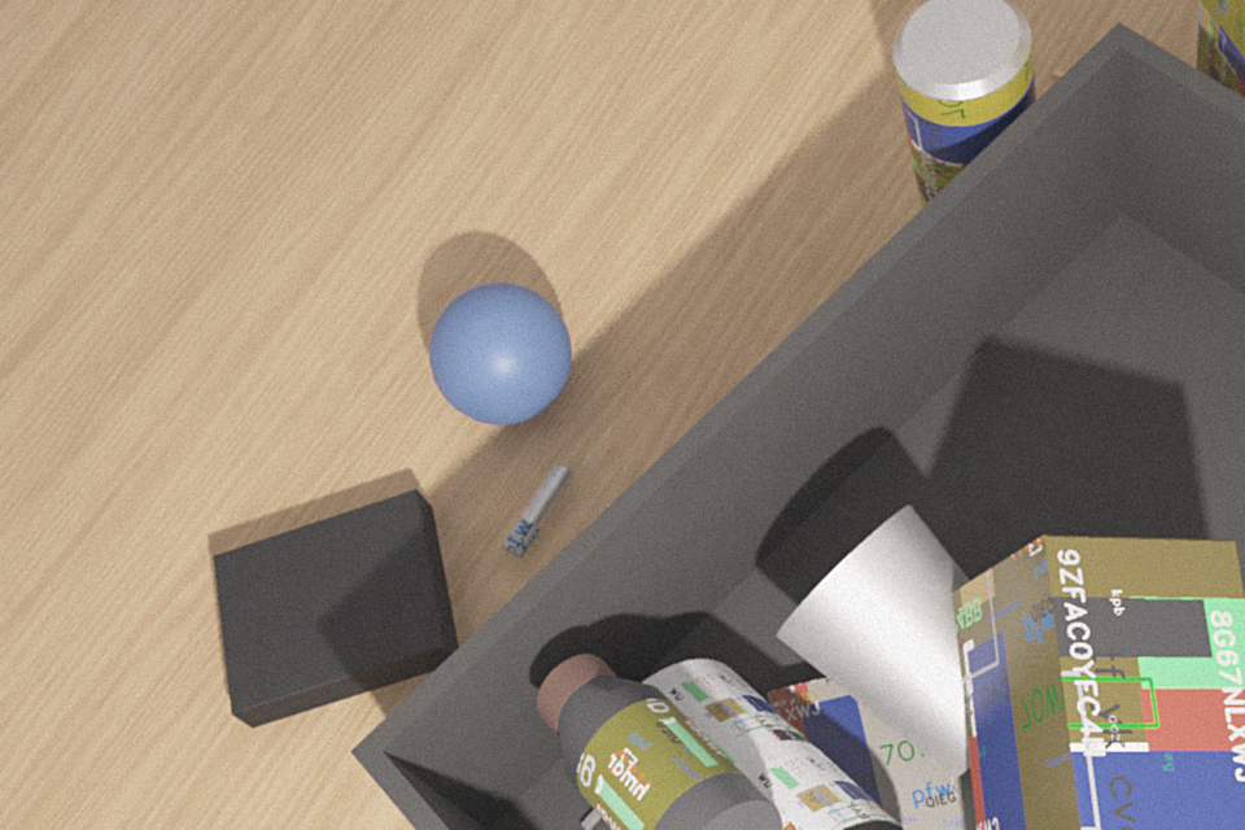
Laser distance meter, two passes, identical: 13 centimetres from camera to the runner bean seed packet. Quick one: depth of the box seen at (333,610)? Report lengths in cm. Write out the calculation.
Actual size ~ 10.2 cm
Endpoints: (224, 643), (444, 574)
Size in pixels = sqrt((444 - 224)**2 + (643 - 574)**2) = 231 px
Focal length ~ 1750 px
Depth = focal length * actual size / size in pixels = 1750 * 10.2 / 231 = 77.3 cm
